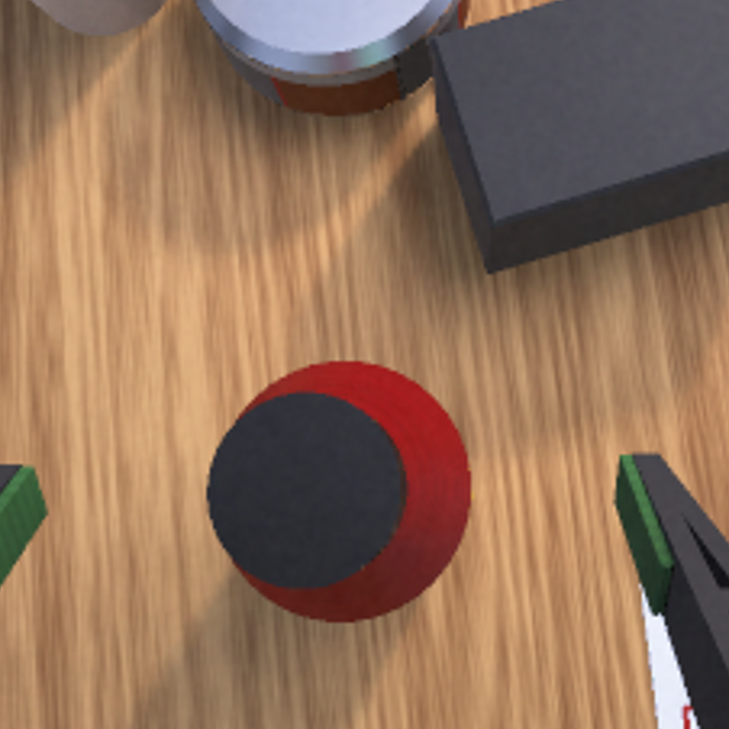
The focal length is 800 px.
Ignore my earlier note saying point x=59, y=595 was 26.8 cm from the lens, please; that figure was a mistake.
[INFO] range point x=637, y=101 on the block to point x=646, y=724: 17.3 cm
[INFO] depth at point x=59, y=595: 25.1 cm
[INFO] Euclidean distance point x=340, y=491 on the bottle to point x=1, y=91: 22.4 cm
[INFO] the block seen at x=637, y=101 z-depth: 20.1 cm
